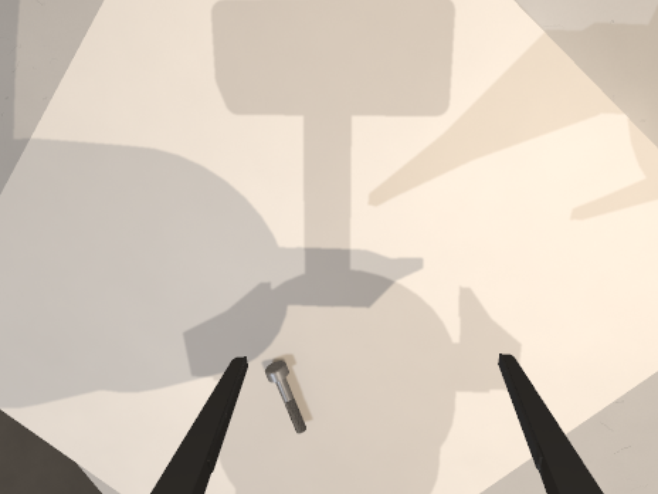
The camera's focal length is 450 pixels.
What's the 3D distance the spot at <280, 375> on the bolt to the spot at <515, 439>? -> It comes to 0.127 m.
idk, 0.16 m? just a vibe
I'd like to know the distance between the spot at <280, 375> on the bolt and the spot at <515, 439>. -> Around 0.127 m.
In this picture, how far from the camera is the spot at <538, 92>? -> Roughly 0.175 m from the viewpoint.
